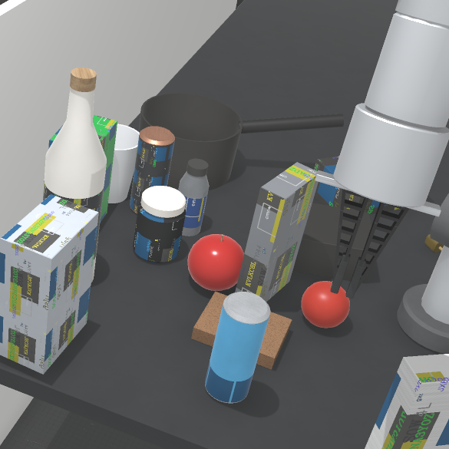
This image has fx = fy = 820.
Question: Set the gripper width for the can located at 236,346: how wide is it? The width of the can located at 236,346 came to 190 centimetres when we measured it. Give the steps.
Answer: 190 centimetres can't be right, so I'll go by the picture.
Depth ≈ 92.7 cm
Edge pixels: (214, 341), (259, 353)
Size in pixels = sqrt((259 - 214)^2 + (353 - 341)^2) = 47 px
Actual size = depth * size in pixels / focal length = 92.7 * 47 / 820 = 5.3 cm
